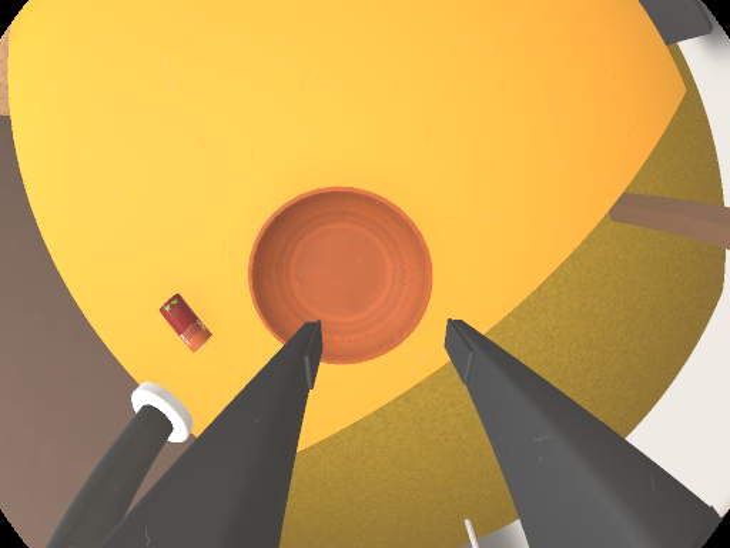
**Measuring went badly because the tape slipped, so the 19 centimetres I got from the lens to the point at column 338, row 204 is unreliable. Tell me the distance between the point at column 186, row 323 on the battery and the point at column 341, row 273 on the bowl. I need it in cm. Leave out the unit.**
14.3

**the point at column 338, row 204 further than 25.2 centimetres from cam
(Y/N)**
N.

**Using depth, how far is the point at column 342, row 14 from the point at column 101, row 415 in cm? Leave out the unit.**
79.6

